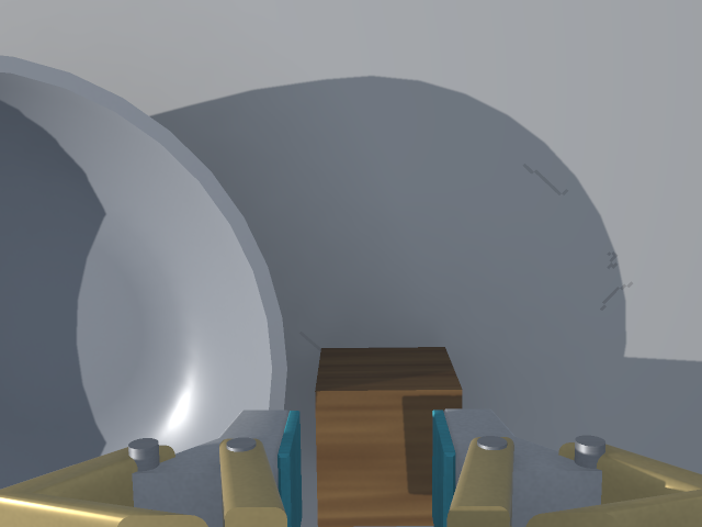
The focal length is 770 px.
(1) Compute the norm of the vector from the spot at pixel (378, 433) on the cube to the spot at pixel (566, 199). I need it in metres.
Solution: 0.07 m
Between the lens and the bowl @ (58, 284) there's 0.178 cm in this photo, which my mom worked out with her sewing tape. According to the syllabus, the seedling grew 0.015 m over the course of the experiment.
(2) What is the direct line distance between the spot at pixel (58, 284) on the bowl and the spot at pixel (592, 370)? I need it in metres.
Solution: 0.128 m
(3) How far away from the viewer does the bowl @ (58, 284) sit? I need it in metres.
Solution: I think there's been a mix-up: it looks like 0.178 m, not 0.178 cm.
